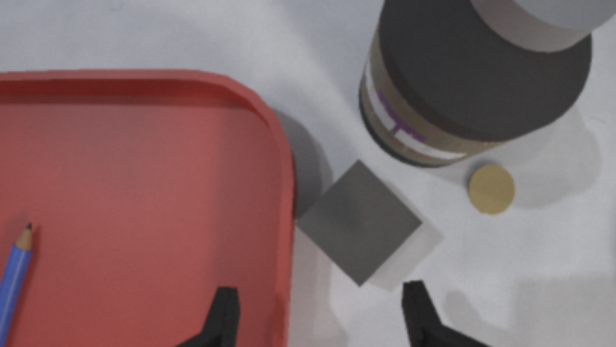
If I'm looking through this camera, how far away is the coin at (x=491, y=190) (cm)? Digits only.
19
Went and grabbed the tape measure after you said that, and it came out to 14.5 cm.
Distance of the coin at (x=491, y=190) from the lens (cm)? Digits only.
14.5
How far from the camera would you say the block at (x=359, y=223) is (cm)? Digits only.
12.4
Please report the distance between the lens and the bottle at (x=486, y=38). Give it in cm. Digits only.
7.1
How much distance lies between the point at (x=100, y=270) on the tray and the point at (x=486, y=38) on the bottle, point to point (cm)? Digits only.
12.9
